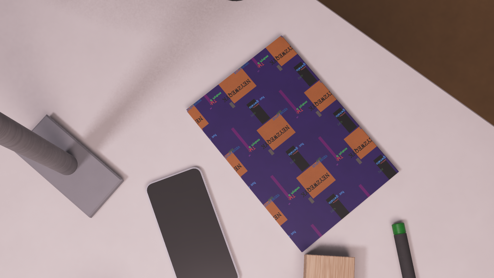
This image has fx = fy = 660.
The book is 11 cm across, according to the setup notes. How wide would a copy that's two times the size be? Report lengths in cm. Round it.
22 cm

